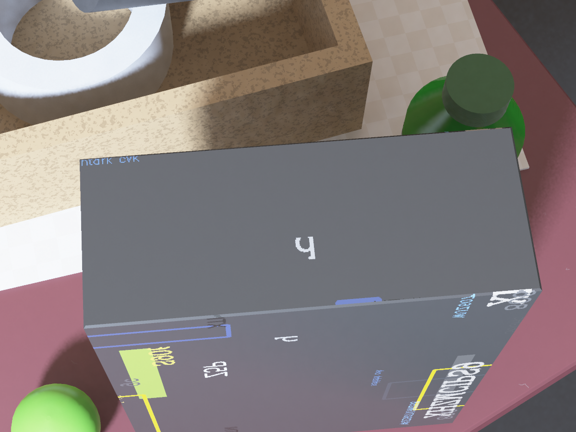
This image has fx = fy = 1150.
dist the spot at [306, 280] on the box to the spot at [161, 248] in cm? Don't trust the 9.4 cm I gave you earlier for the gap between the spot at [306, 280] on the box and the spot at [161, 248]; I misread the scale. In the real scene, the spot at [306, 280] on the box and the spot at [161, 248] are separated by 5.1cm, point to point.
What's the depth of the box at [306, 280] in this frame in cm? Relative to the camera, the box at [306, 280] sits at a depth of 39.2cm.
